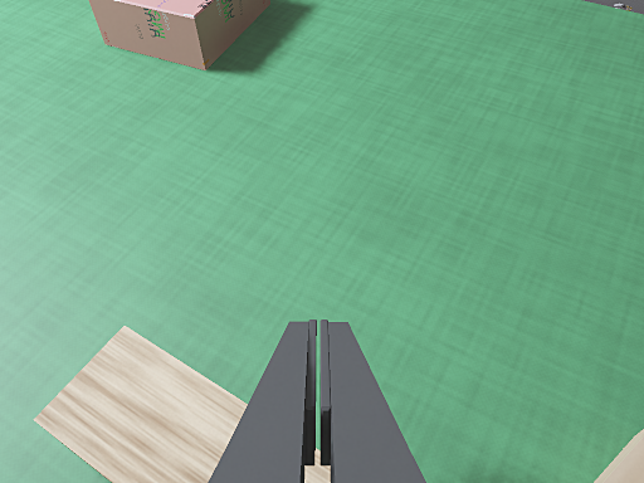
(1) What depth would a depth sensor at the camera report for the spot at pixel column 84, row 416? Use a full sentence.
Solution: Seen from the camera, the spot at pixel column 84, row 416 lies at a depth of 148 mm.
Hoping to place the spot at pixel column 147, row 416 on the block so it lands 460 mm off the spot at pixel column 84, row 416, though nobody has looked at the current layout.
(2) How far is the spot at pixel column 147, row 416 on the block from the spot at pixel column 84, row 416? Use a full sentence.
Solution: From the spot at pixel column 147, row 416 on the block to the spot at pixel column 84, row 416 it is 17 mm.
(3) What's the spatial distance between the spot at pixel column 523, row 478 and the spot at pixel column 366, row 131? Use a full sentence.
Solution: Between the spot at pixel column 523, row 478 and the spot at pixel column 366, row 131, the distance is 161 mm.
